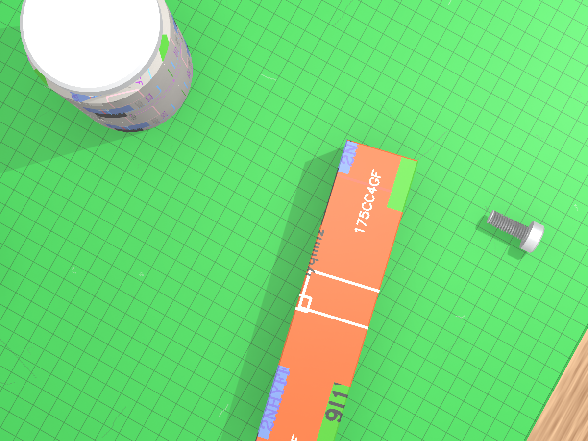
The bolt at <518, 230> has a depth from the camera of 703mm.
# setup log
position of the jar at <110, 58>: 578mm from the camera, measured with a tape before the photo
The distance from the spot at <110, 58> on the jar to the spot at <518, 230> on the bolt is 280mm.
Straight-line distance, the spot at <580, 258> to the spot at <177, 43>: 288mm.
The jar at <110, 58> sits 578mm from the camera.
